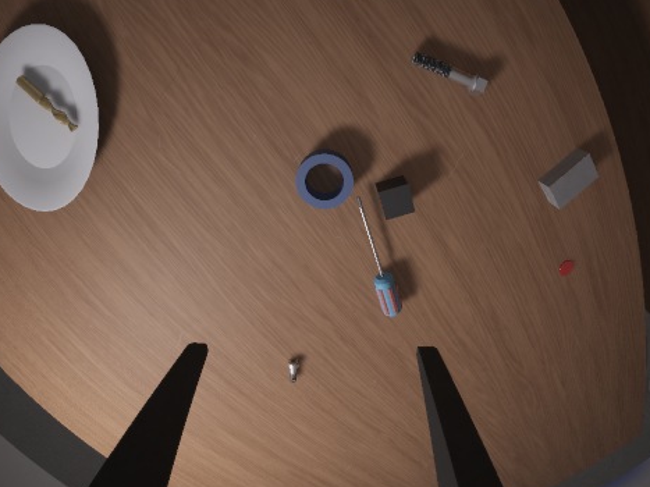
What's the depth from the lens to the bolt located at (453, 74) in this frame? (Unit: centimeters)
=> Roughly 25.2 centimeters
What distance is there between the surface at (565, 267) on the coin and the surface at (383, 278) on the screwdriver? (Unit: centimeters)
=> Roughly 21.3 centimeters
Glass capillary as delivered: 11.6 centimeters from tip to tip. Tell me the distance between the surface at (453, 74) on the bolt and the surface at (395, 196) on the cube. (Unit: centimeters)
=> Roughly 11.1 centimeters
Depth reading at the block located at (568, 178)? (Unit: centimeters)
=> Roughly 27.7 centimeters
